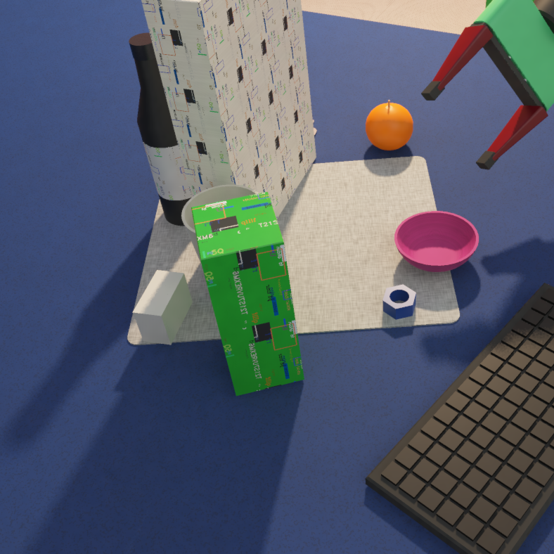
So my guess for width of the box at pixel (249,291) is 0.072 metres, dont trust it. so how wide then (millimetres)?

About 68 millimeters across.

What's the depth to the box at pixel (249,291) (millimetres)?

It's 604 millimeters away.

